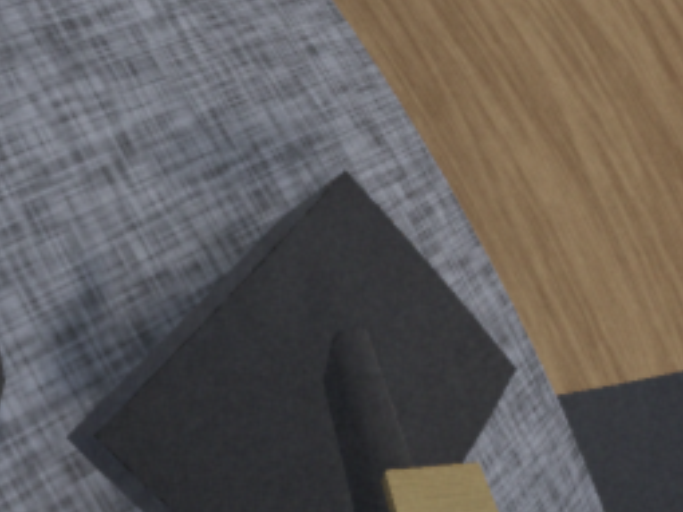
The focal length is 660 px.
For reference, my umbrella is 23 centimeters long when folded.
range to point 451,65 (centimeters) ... 76
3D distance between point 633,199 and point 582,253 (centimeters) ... 10
